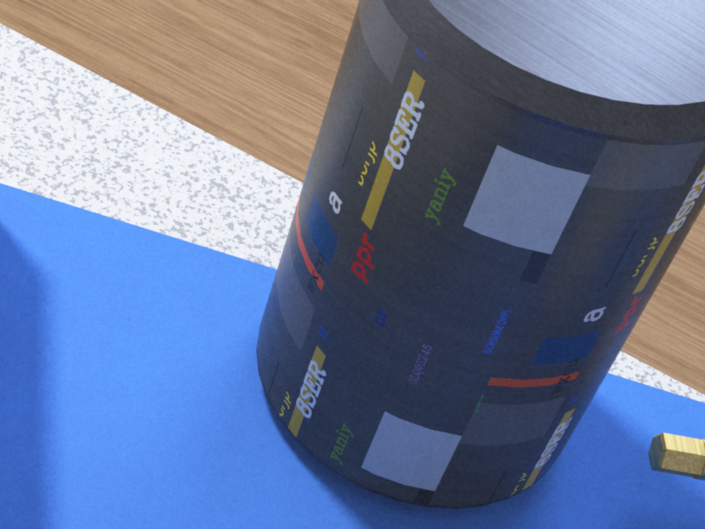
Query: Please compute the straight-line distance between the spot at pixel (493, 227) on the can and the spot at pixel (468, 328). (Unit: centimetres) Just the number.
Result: 2.4
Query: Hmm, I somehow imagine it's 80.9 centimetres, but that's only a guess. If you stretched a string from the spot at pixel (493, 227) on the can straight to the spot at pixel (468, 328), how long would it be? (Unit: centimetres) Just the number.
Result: 2.4
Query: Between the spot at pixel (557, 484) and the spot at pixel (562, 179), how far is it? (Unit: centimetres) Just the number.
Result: 10.3
